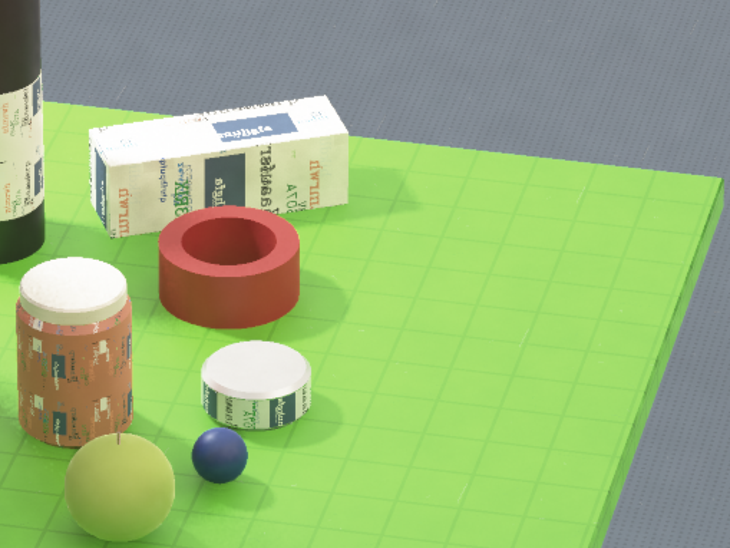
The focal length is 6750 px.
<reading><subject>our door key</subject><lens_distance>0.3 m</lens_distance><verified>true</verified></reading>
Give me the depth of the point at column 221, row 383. That's 5.19 m.
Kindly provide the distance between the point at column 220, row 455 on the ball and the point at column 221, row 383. Just about 0.1 m.
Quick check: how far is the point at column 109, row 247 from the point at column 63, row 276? They're about 0.29 m apart.
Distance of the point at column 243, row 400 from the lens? Roughly 5.18 m from the viewpoint.
